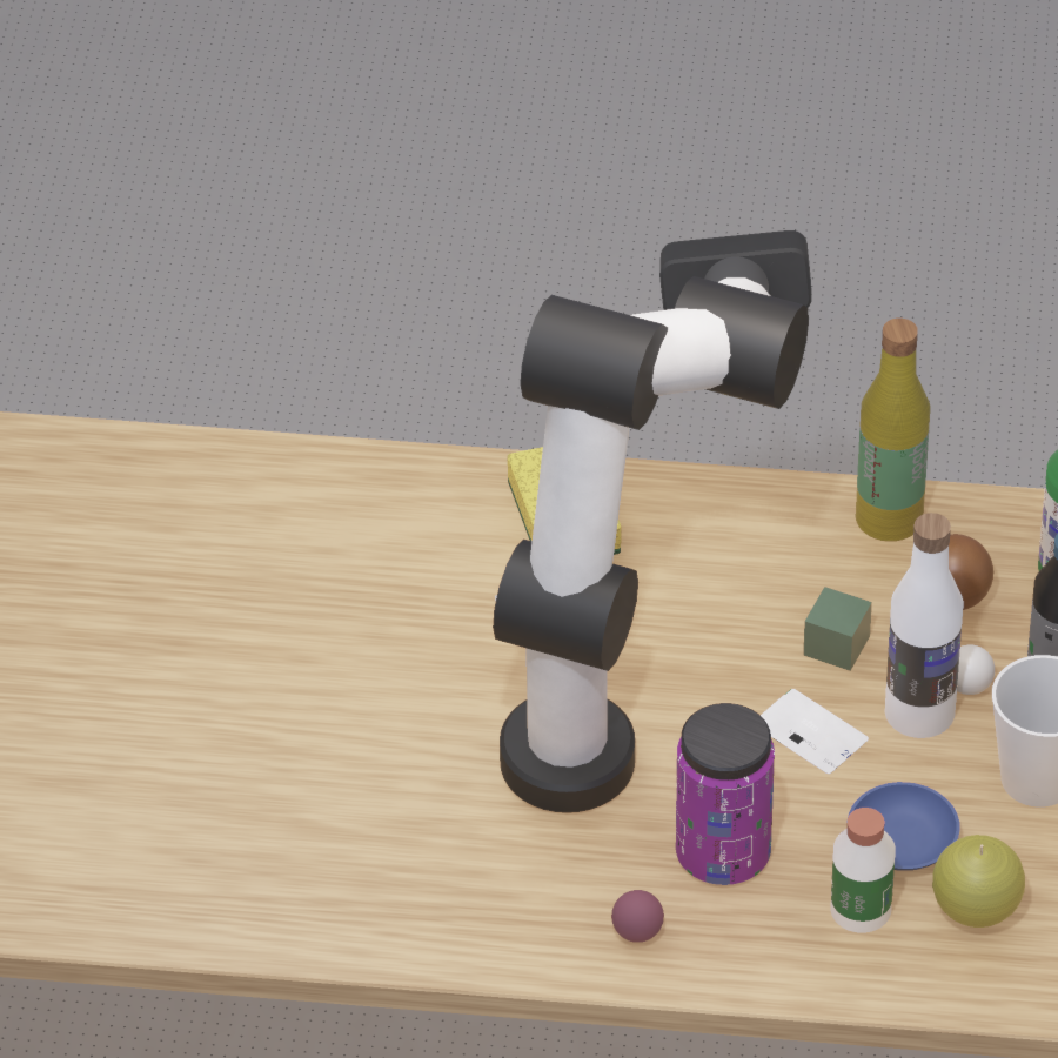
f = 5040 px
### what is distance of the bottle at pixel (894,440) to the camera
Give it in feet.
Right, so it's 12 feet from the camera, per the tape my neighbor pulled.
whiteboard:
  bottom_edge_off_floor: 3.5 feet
12

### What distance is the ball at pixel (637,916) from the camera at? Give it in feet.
11.3

